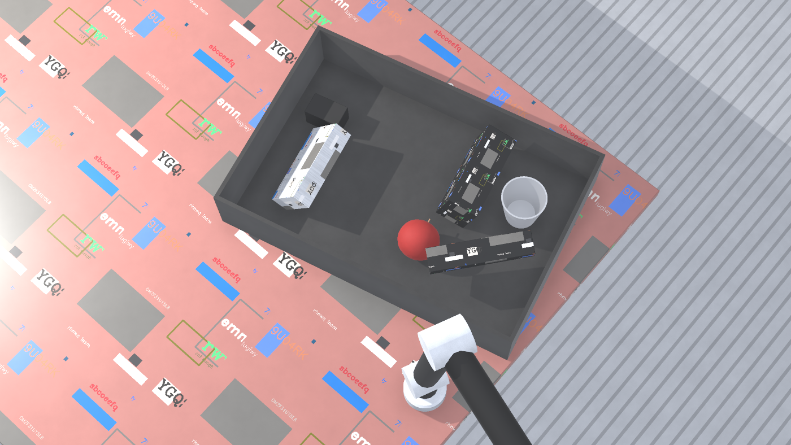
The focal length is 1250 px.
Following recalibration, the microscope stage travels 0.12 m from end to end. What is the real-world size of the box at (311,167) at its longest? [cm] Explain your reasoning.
Depth ≈ 234.1 cm
Edge pixels: (286, 209), (337, 124)
Apparent size = √((337 − 286)² + (209 − 124)²) = 99 px
Physical size = depth × apparent size ÷ focal length = 234.1 × 99 ÷ 1250 = 18.5 cm
